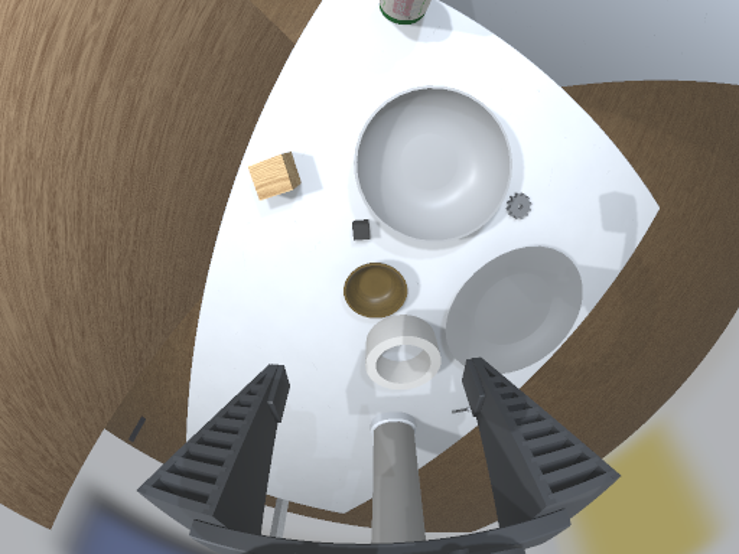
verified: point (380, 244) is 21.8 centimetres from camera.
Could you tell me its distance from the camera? 21.8 centimetres
